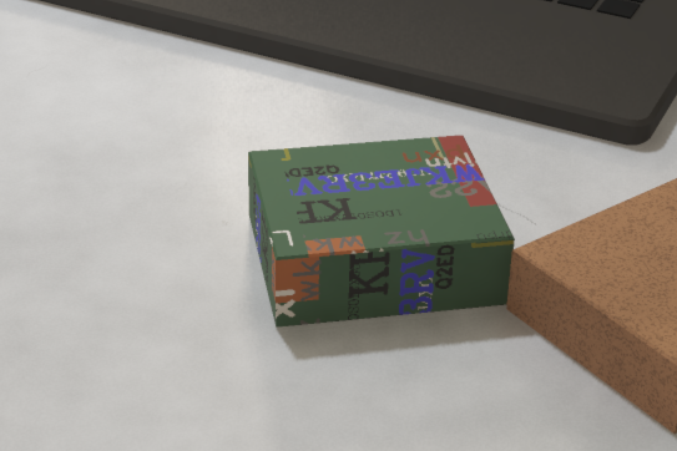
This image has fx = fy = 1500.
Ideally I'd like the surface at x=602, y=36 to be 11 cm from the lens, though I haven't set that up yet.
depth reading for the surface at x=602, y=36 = 66.6 cm.
